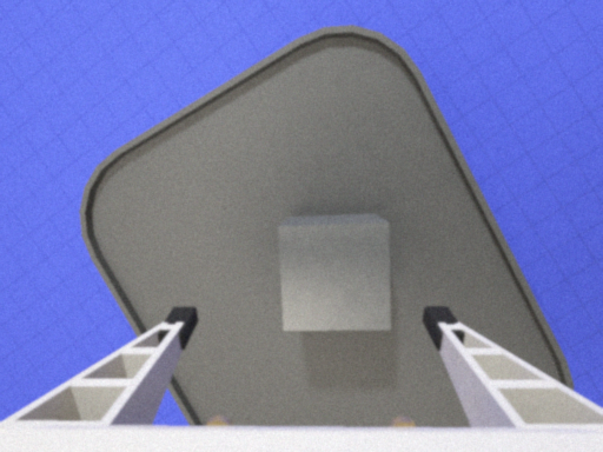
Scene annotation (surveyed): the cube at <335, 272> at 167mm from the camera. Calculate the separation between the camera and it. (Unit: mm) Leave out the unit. 167
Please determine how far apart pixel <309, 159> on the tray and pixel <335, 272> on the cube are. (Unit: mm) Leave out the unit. 80
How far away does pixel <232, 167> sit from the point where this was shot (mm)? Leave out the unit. 218
